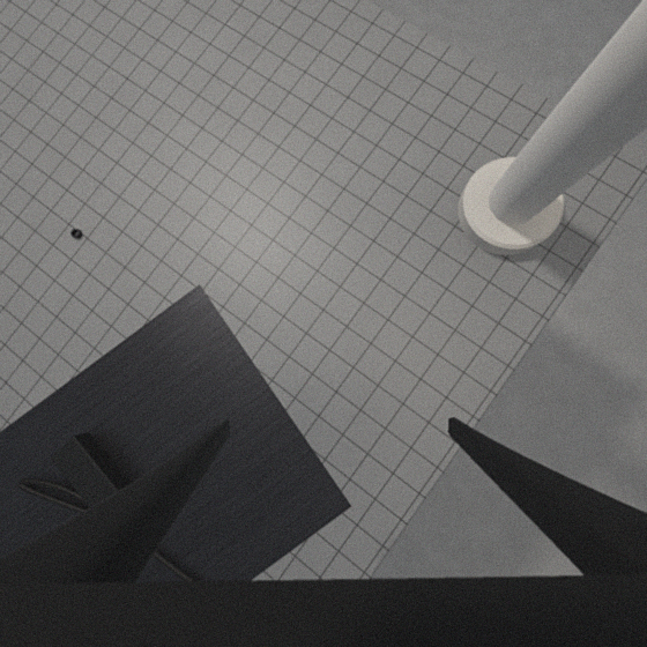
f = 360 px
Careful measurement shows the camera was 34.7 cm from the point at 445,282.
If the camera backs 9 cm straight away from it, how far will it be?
It works out to 43.7 cm.
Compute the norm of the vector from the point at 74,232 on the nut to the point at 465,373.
It comes to 43.3 cm.
